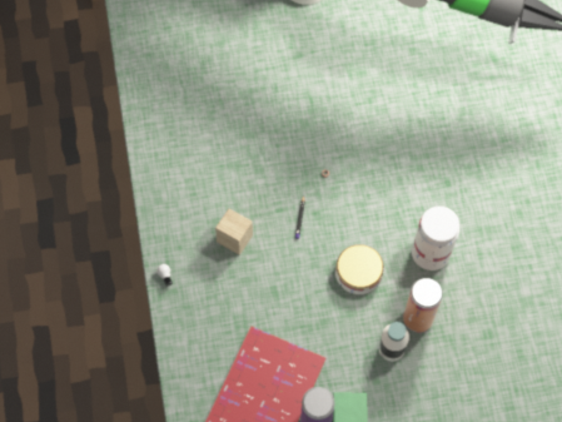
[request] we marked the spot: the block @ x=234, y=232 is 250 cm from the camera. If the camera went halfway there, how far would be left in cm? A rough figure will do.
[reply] That would be 125 cm.
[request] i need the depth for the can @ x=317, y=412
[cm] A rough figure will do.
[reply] The camera is 226 cm from the can @ x=317, y=412.
